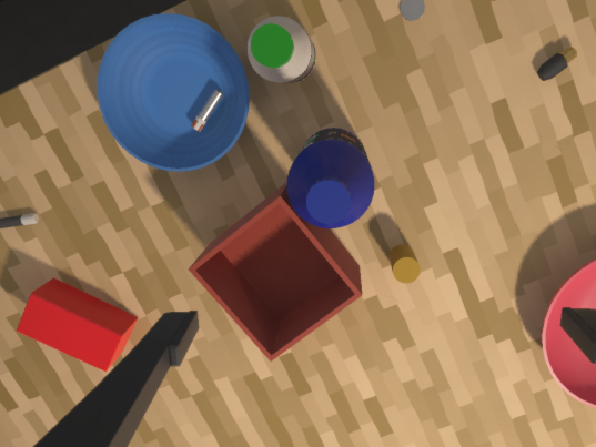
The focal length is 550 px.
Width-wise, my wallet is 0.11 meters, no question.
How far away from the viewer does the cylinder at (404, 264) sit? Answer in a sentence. That's 0.54 meters.
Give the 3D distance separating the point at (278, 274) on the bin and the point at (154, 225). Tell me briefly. Around 0.14 meters.
